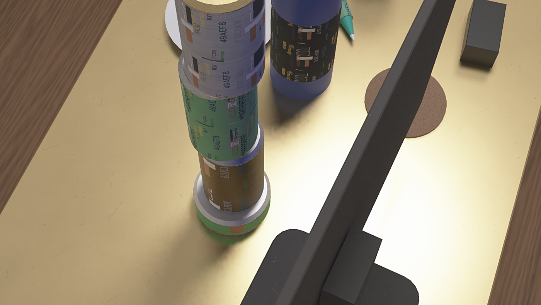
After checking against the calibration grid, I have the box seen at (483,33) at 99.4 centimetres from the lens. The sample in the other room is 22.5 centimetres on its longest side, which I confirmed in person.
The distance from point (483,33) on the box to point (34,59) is 119 centimetres.
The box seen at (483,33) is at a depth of 99.4 centimetres.
